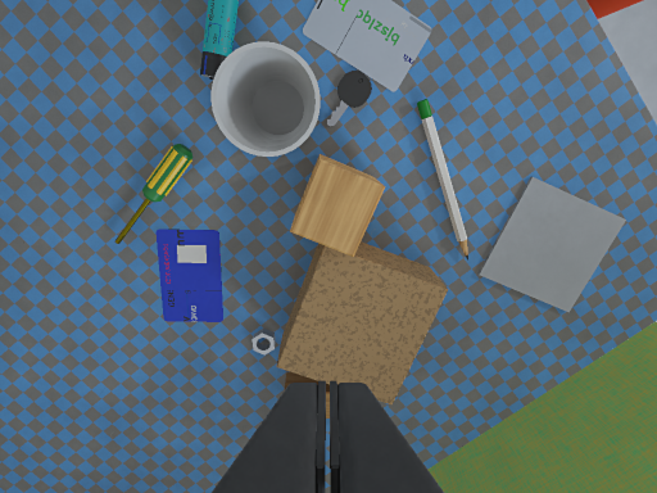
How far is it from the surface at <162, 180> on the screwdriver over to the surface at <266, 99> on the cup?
4.1 inches
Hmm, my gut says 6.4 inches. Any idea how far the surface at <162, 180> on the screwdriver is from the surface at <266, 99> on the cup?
4.1 inches
